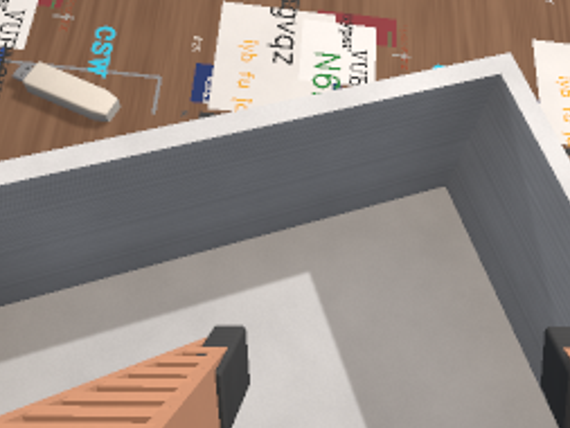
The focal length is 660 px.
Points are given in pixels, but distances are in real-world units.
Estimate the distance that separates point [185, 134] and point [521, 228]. Approximately 11.9 centimetres.
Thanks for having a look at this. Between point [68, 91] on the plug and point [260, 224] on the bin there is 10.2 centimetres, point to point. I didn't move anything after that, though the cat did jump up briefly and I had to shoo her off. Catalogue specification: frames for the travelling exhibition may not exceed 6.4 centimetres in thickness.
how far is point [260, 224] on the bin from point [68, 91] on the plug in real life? 10.2 centimetres.
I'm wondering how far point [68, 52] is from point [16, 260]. Approximately 12 centimetres.
